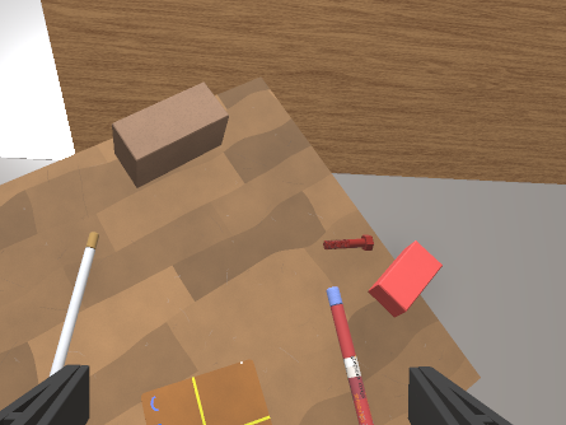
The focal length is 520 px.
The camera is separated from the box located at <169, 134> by 414 mm.
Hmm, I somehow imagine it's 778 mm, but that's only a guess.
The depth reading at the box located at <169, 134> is 414 mm.
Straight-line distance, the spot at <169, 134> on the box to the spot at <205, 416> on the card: 213 mm.
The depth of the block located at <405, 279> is 444 mm.
